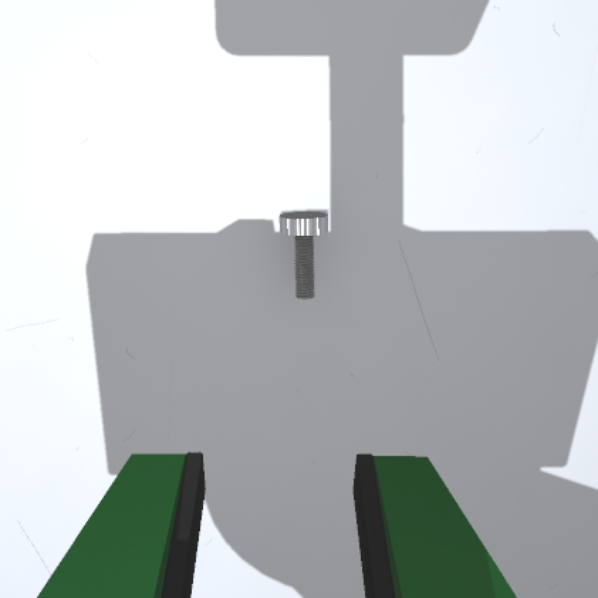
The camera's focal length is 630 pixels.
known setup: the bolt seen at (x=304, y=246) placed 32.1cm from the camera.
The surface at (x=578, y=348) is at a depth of 37.1cm.
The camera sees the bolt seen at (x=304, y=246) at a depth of 32.1cm.
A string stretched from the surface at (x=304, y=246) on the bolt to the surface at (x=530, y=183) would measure 12.7cm.
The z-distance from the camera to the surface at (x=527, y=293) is 35.8cm.
